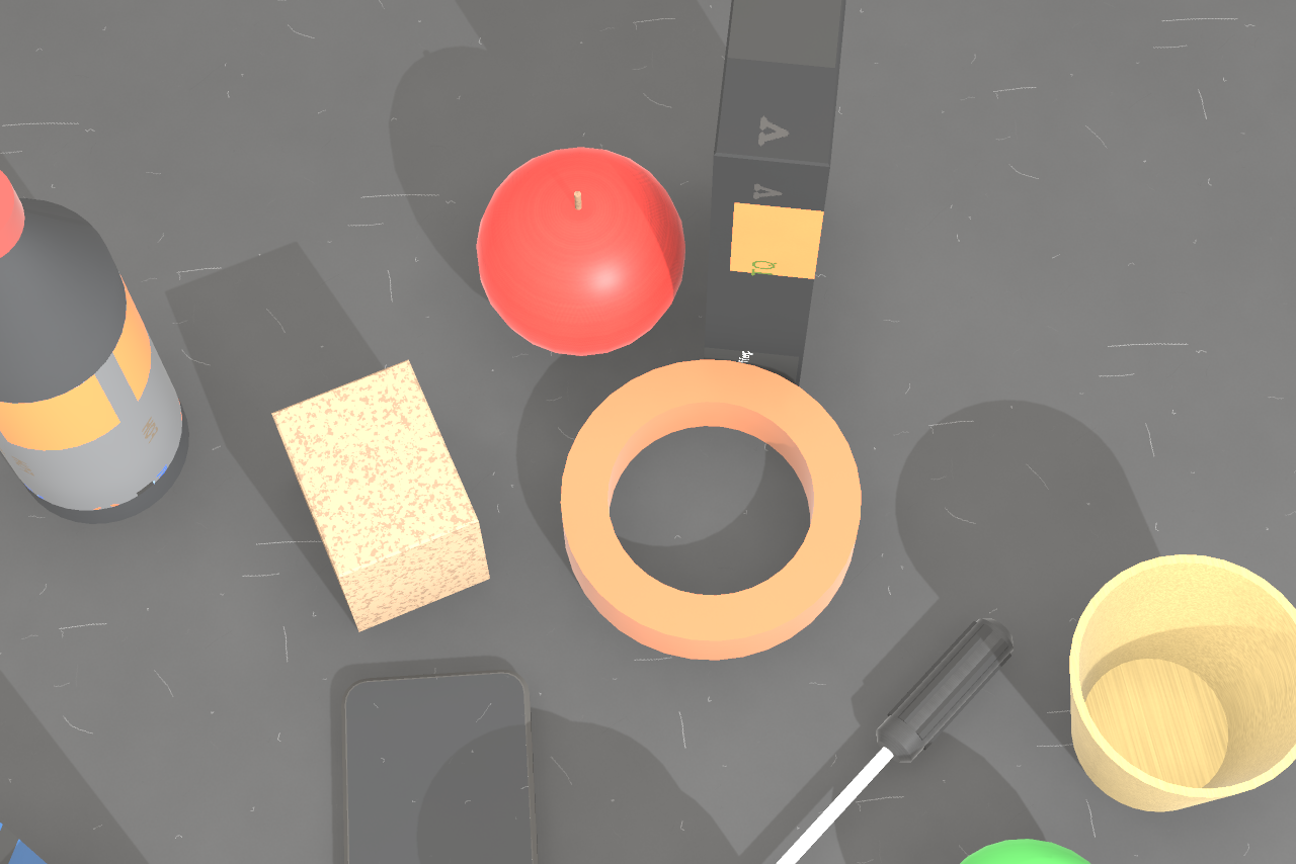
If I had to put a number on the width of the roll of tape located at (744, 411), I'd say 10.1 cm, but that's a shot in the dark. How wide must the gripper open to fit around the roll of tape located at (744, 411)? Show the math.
Distance from the camera ≈ 88.0 cm
Edge pixels: (561, 509), (860, 509)
Apparent span = 860 − 561 = 299 px
Focal length ≈ 2400 px
Actual span = distance from the camera × apparent span ÷ focal length = 88.0 × 299 ÷ 2400 = 11.0 cm
